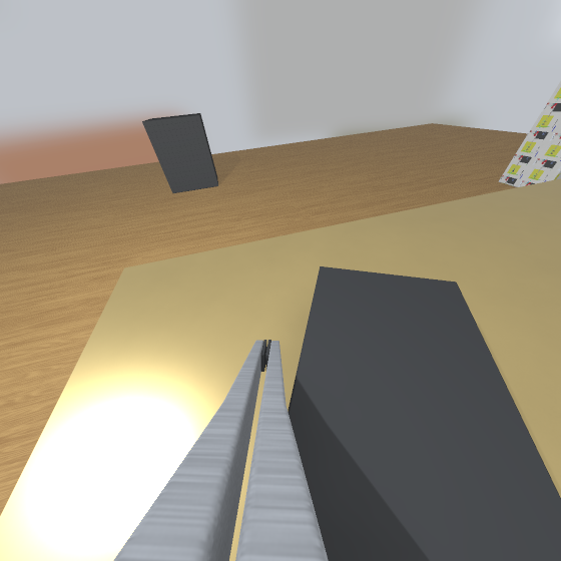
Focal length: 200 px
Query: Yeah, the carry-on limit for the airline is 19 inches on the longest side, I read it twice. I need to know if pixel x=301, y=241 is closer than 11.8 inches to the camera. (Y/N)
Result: Y.
